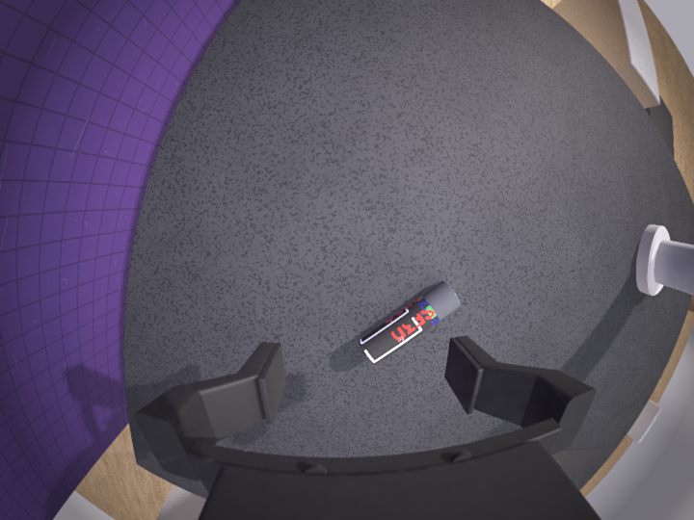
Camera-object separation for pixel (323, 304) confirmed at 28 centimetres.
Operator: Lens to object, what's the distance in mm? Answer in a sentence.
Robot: That's 280 millimeters.
